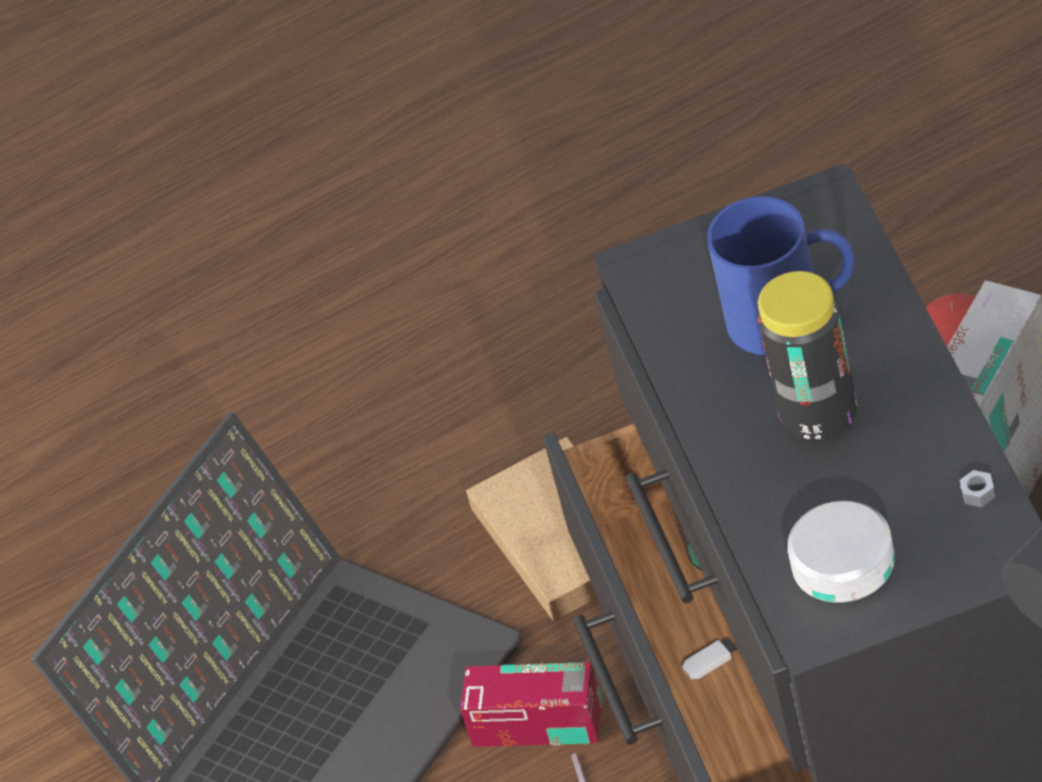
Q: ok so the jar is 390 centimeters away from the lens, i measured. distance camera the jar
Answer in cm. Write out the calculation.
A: Depth = 390.0 cm (as stated)
No estimate is needed, so the answer is 390.0 cm.
